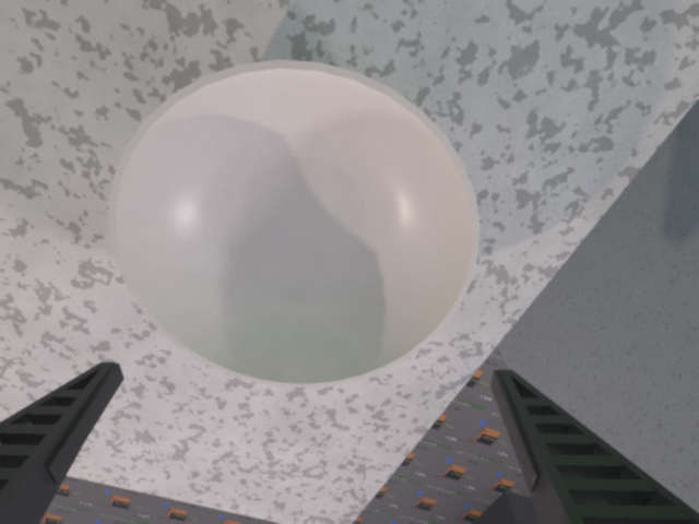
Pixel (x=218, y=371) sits 299 millimetres from the camera.
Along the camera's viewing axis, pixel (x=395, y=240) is 240 millimetres out.
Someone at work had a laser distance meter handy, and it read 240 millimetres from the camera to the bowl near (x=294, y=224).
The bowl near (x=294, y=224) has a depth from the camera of 240 millimetres.
